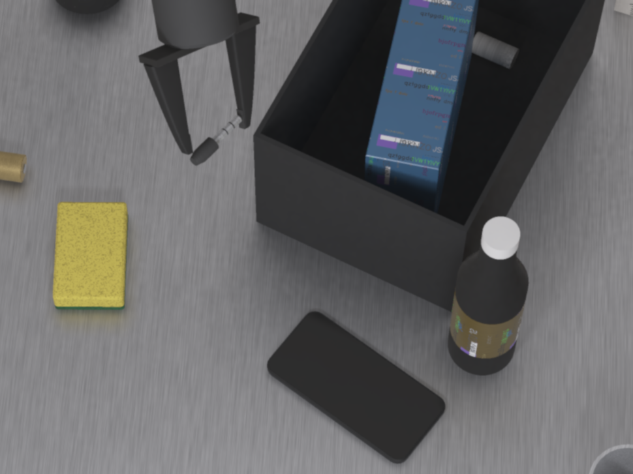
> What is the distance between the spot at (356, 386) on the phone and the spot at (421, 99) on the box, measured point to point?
about 0.9 ft
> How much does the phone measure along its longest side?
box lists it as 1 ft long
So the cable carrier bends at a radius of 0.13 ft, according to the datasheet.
1 ft
